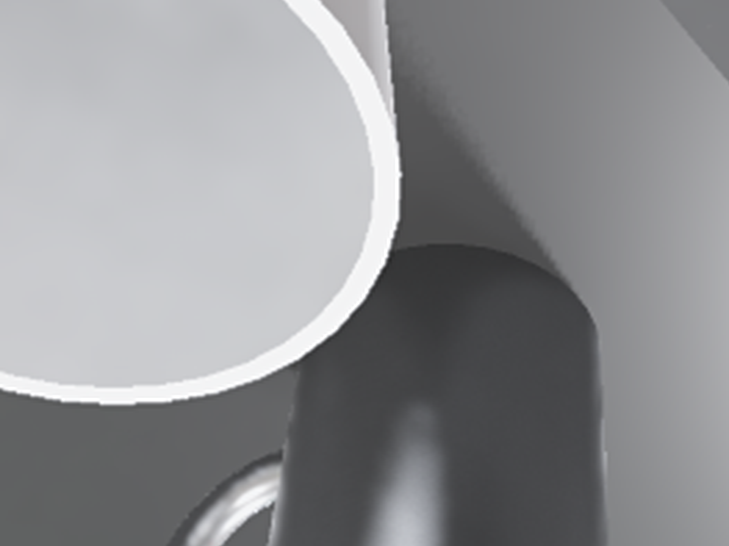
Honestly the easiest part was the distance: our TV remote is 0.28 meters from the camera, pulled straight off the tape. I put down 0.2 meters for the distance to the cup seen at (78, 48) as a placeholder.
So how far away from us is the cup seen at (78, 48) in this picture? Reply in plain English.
The depth is 0.25 meters.
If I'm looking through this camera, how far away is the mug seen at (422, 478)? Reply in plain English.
0.27 meters from the camera.
